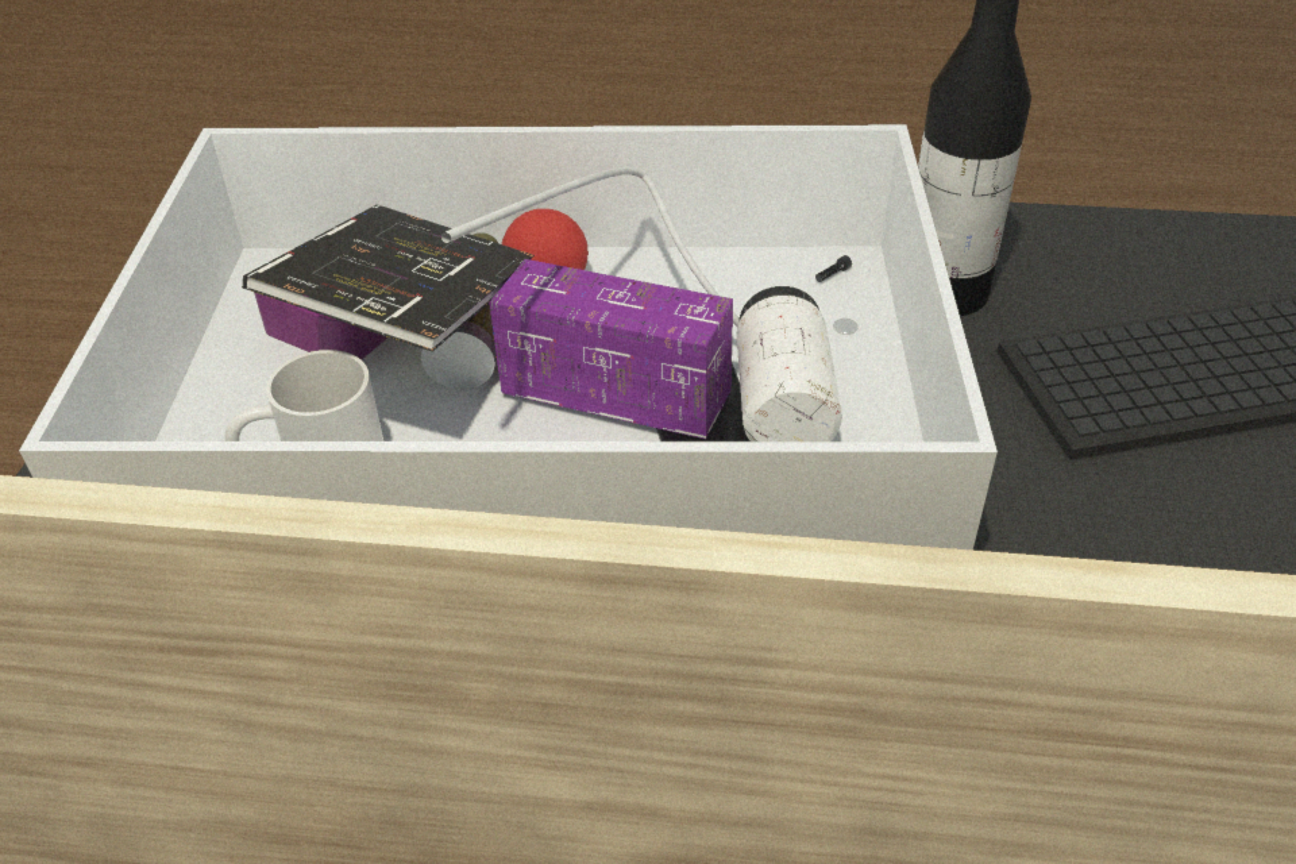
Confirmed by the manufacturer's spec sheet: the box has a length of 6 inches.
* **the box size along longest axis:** 6 inches
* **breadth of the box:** 3 inches
